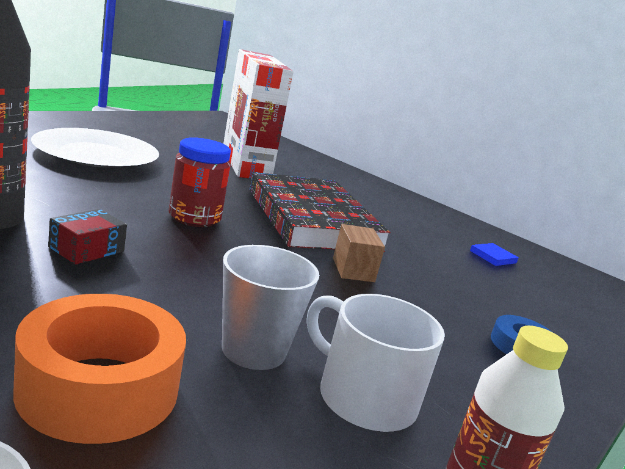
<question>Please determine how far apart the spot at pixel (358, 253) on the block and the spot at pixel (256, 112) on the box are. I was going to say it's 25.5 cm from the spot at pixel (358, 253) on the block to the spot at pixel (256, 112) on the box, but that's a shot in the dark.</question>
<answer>35.4 cm.</answer>
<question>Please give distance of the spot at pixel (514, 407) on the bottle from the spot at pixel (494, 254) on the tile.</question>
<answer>53.1 cm.</answer>
